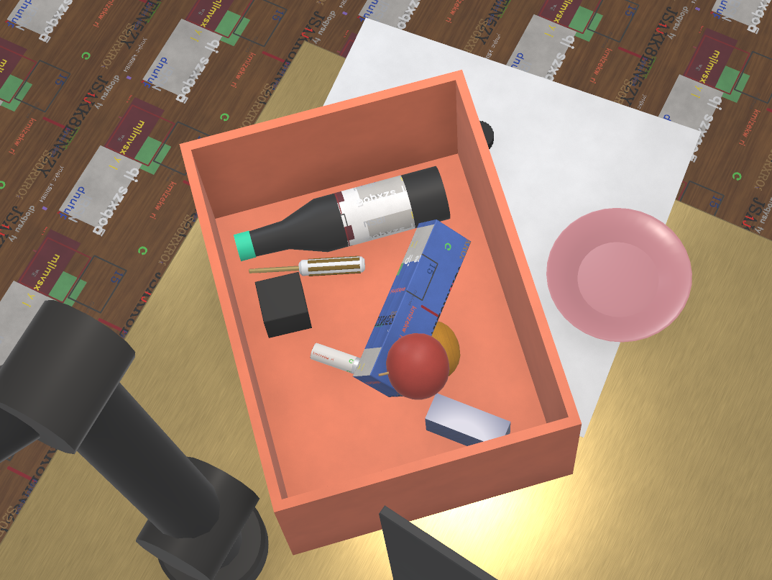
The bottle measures 6 cm across.
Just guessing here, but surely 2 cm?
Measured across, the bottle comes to 6 cm.
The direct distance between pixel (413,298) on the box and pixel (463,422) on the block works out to 14 cm.
